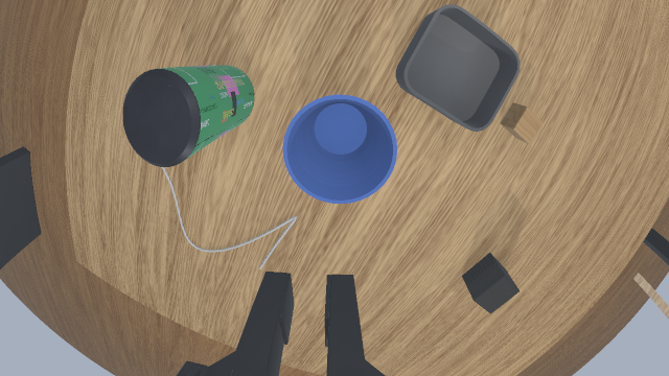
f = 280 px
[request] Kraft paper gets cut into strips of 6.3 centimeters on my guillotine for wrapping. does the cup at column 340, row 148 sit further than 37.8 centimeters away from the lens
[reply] no
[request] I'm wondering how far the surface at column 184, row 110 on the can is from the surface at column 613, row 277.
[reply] My estimate is 77.4 centimeters.
